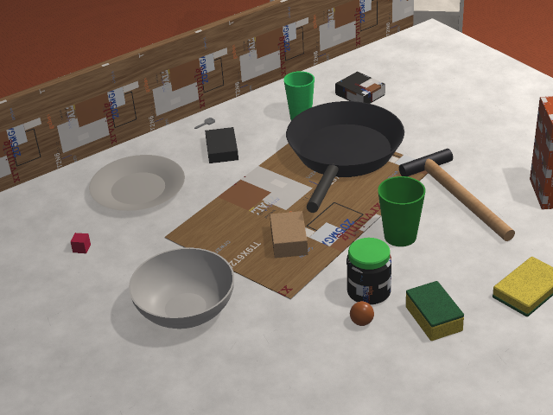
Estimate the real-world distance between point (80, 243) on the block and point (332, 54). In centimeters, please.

94 cm

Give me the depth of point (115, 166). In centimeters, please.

199 cm

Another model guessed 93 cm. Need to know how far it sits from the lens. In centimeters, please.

199 cm

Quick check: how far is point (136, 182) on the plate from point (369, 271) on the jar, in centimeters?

58 cm

